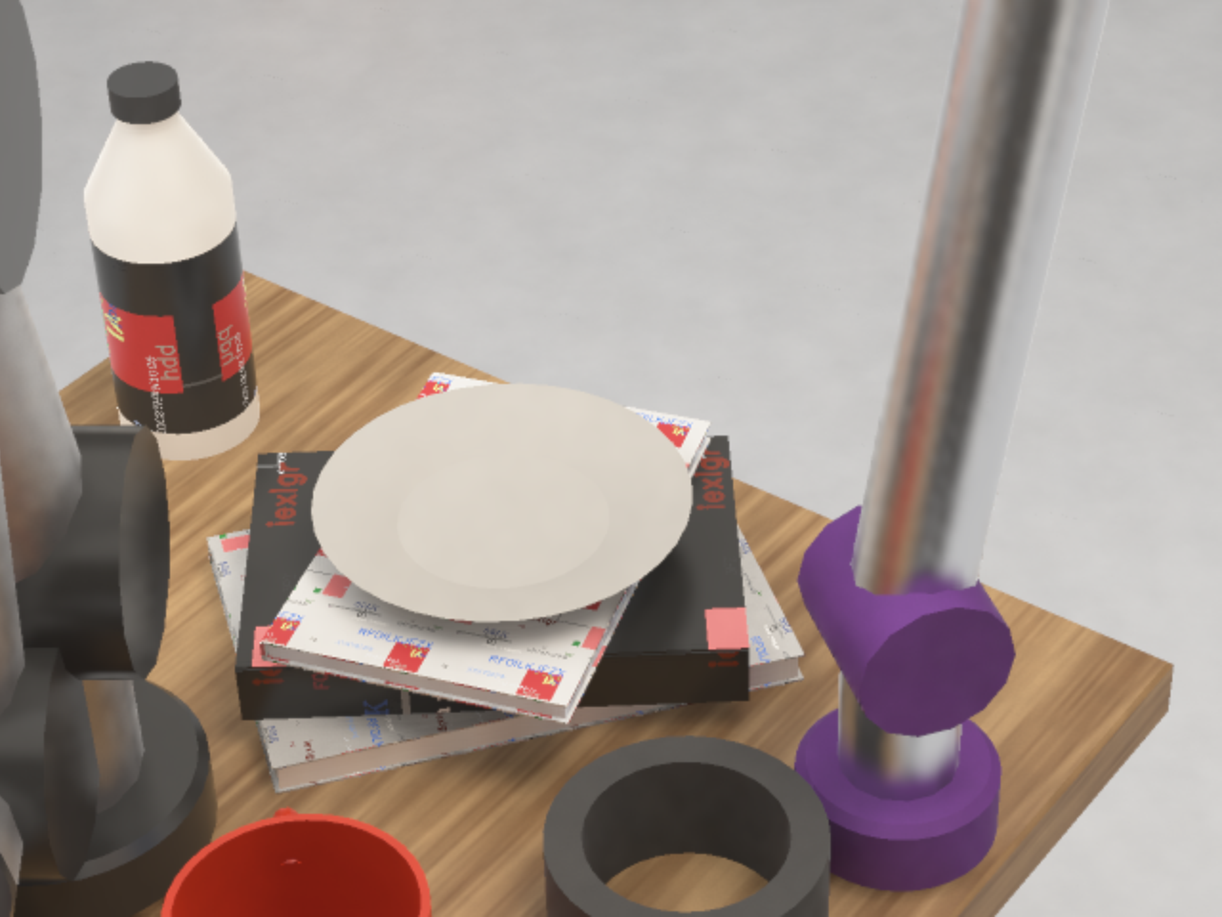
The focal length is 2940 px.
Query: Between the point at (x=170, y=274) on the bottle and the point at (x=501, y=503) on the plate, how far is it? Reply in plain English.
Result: From the point at (x=501, y=503) on the plate to the point at (x=170, y=274) on the bottle it is 0.18 metres.
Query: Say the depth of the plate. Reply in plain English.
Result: The depth of the plate is 1.21 metres.
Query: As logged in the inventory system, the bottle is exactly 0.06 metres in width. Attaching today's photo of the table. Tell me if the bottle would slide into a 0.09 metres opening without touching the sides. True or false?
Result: True
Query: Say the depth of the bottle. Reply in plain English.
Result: The scene depth at the bottle is 1.21 metres.
